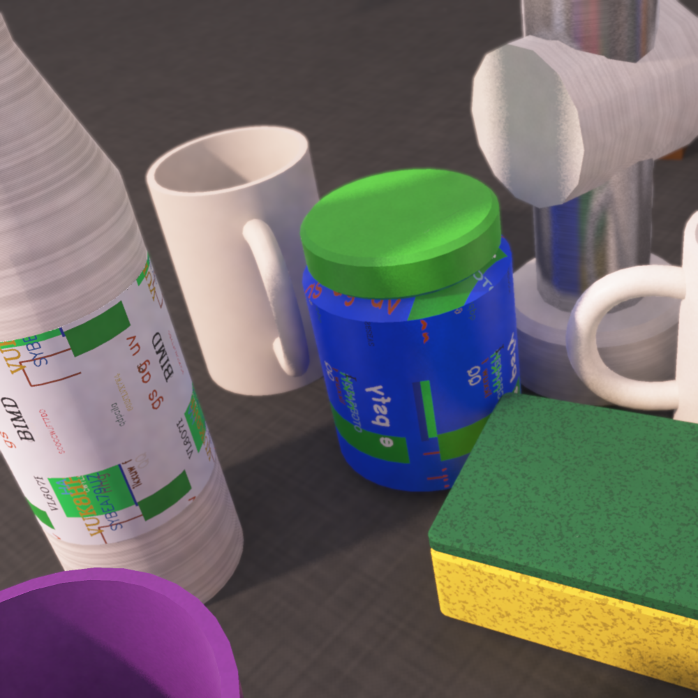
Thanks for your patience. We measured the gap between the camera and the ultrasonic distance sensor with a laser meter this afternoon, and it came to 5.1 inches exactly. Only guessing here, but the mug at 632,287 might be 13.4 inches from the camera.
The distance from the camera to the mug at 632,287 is 10.8 inches.
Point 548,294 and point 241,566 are 6 inches apart.
